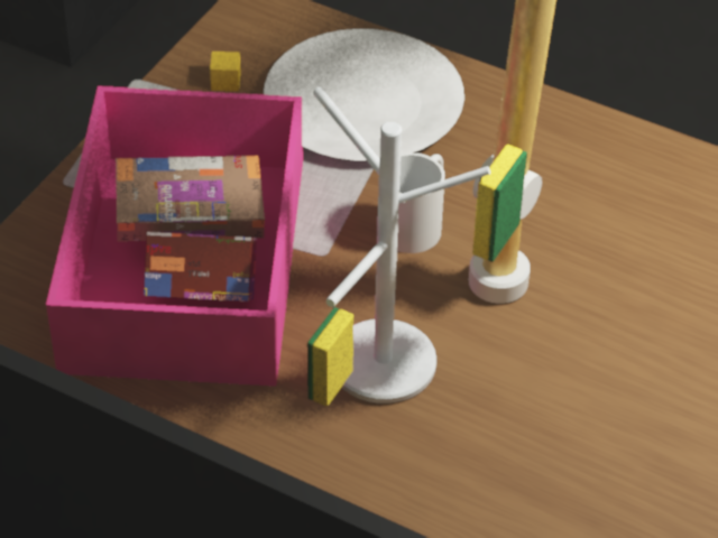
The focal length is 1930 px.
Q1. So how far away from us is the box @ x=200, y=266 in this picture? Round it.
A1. 8 feet

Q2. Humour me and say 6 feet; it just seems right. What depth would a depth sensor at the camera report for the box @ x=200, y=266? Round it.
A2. 8 feet

